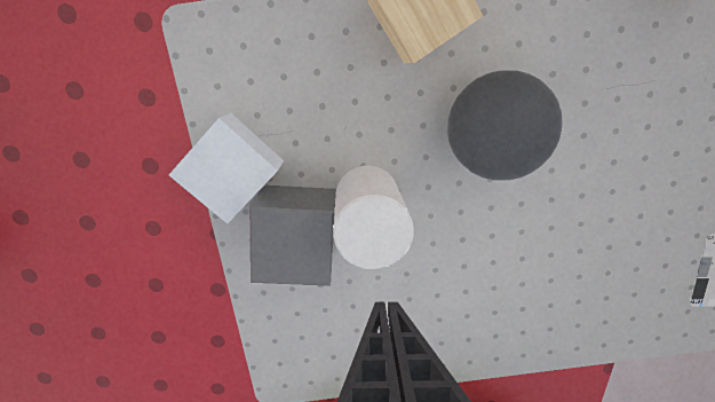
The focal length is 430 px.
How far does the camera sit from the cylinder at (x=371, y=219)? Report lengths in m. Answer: 0.202 m
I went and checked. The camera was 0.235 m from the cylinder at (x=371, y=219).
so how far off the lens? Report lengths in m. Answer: 0.235 m
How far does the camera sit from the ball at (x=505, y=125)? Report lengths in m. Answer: 0.23 m
